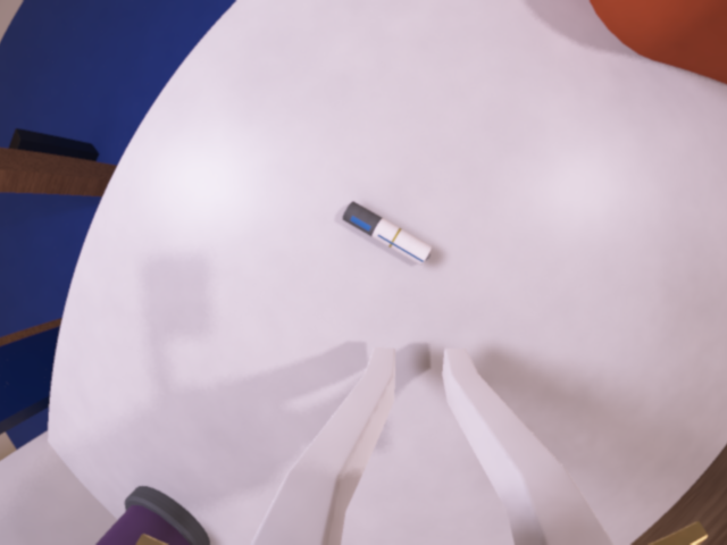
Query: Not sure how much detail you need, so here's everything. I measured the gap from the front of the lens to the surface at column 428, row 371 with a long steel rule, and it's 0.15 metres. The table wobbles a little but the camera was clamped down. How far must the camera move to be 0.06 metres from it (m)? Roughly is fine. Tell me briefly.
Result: That would be 0.09 metres.
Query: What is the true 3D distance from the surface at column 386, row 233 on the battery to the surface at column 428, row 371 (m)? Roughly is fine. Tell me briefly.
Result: It comes to 0.07 metres.
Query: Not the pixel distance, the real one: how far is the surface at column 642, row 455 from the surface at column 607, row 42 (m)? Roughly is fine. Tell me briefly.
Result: 0.25 metres
